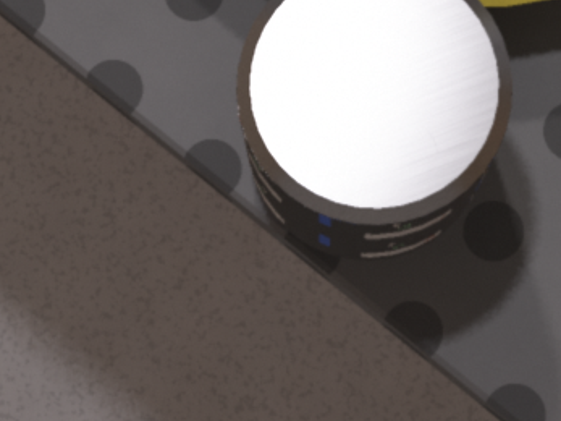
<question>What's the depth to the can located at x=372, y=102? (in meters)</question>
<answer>Approximately 0.614m.</answer>
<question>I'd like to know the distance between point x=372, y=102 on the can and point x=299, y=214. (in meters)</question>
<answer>Approximately 0.046m.</answer>
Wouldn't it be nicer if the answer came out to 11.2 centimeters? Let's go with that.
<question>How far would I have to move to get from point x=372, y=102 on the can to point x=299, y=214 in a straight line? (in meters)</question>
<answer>Approximately 0.046m.</answer>
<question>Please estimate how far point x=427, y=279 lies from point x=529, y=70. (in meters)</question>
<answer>Approximately 0.073m.</answer>
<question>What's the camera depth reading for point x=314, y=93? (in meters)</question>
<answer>Approximately 0.614m.</answer>
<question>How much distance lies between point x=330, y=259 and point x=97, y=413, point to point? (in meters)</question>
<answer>Approximately 0.845m.</answer>
